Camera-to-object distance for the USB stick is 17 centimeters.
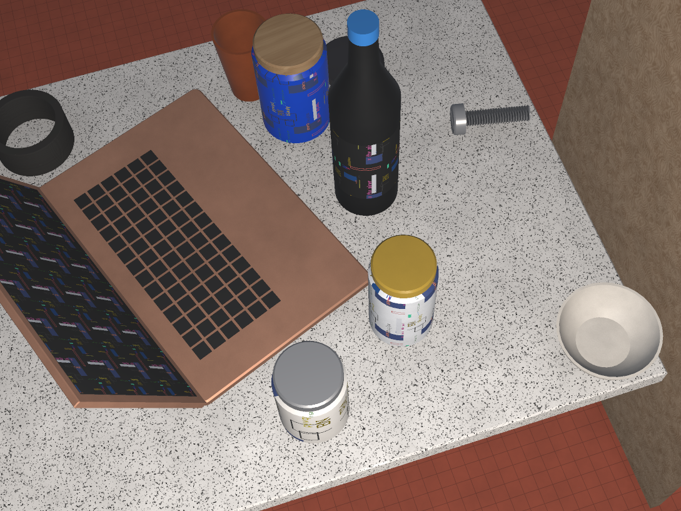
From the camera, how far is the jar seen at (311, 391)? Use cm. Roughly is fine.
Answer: 95 centimeters
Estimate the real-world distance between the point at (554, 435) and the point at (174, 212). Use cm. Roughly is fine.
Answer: 109 centimeters
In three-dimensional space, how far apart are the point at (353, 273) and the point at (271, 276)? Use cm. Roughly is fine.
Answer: 9 centimeters
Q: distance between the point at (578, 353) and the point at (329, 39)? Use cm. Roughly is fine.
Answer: 52 centimeters
